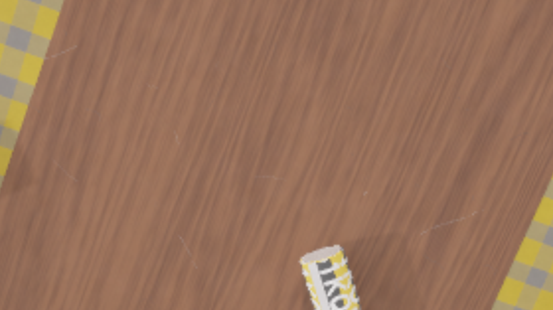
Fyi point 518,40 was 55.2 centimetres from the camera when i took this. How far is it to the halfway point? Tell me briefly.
That comes to 27.6 centimetres.
